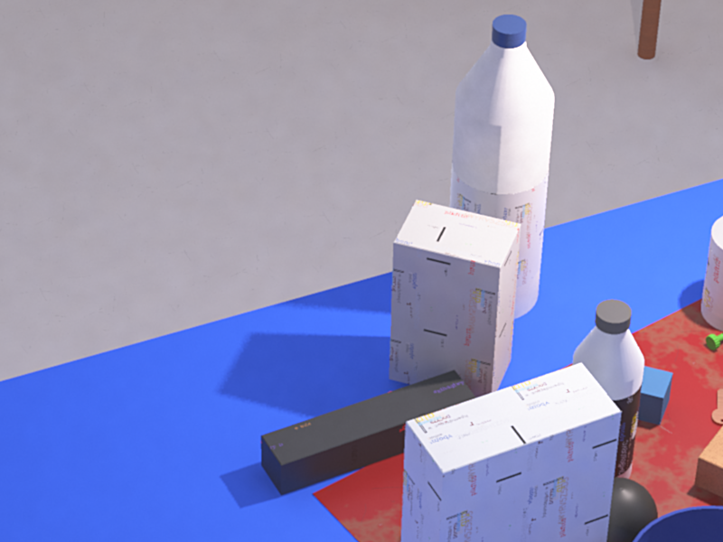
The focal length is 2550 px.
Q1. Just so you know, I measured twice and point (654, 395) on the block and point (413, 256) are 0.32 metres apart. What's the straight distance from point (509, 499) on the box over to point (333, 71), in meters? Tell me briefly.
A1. Straight line: 2.48 metres.

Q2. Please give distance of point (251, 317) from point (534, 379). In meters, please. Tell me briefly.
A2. 0.56 metres

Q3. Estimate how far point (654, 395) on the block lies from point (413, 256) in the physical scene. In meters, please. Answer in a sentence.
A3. It comes to 0.32 metres.

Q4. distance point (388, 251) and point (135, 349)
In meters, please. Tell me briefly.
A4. Straight line: 1.58 metres.

